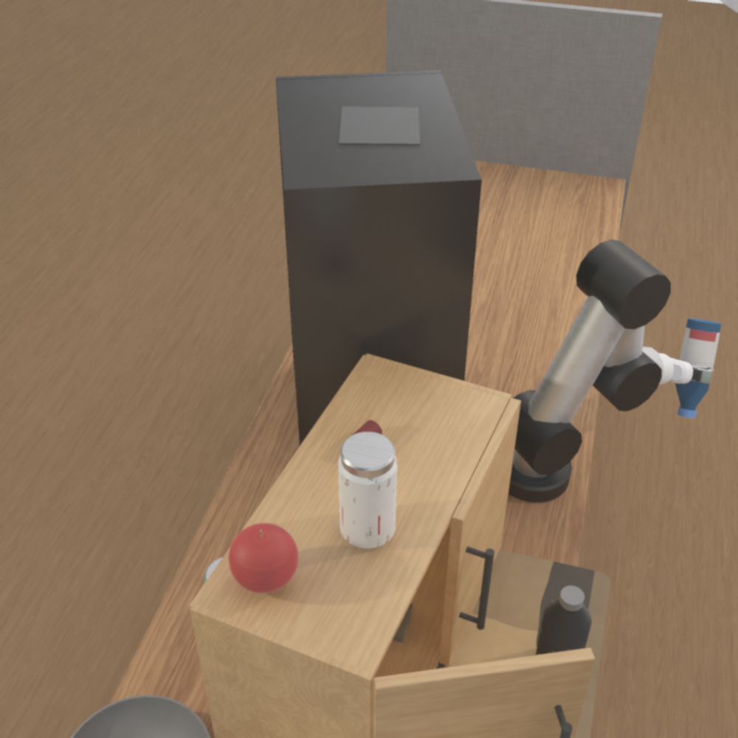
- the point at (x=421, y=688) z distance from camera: 39.5 inches
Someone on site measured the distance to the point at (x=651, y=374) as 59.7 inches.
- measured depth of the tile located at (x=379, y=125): 53.2 inches
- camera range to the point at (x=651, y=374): 59.7 inches
